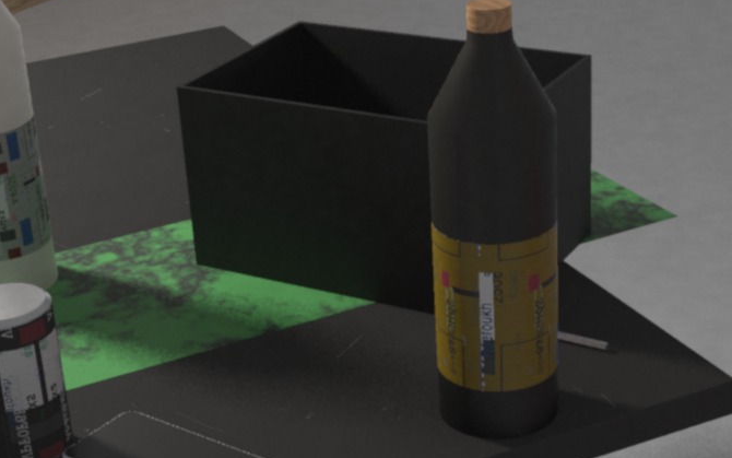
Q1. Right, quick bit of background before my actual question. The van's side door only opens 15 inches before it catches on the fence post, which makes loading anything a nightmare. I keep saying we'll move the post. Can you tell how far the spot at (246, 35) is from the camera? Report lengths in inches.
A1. 201.6 inches

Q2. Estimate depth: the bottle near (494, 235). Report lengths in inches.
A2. 42.9 inches

